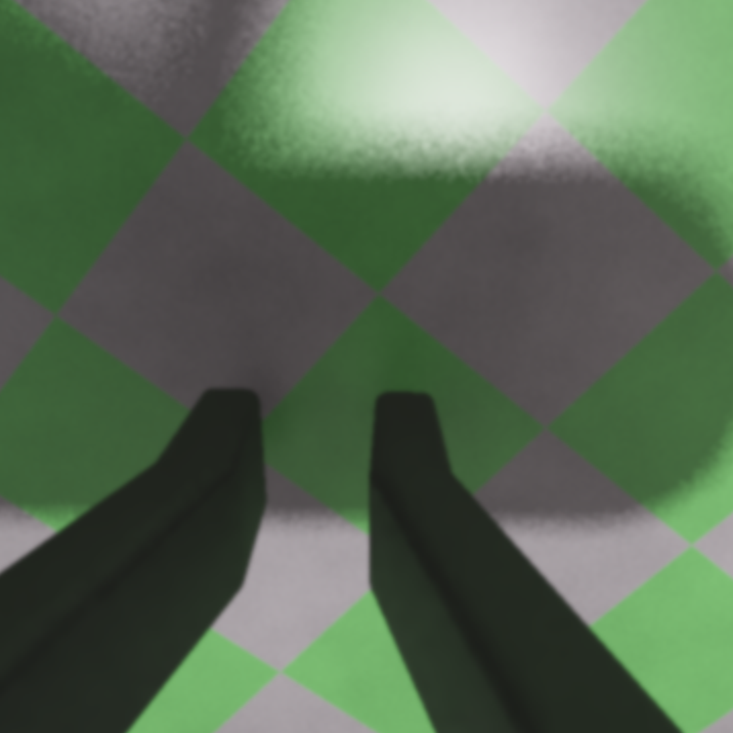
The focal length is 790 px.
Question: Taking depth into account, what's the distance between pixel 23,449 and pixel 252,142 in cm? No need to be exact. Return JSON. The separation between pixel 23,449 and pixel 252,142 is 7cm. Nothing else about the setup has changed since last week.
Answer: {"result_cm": 7}

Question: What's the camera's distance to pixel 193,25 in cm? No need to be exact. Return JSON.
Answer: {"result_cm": 11}

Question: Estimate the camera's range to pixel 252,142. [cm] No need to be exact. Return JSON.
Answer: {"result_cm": 12}

